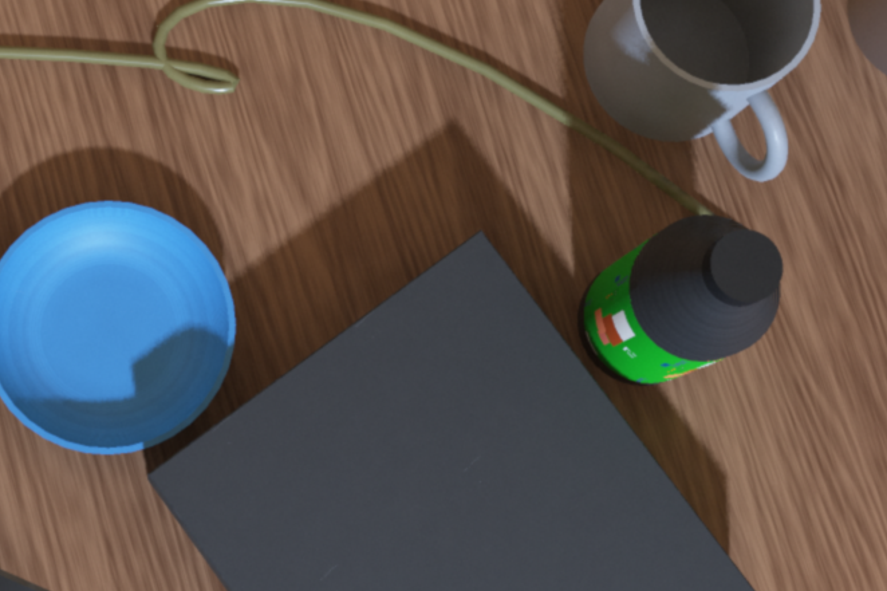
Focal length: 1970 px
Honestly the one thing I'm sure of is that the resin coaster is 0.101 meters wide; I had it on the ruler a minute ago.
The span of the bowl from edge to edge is 0.12 meters.
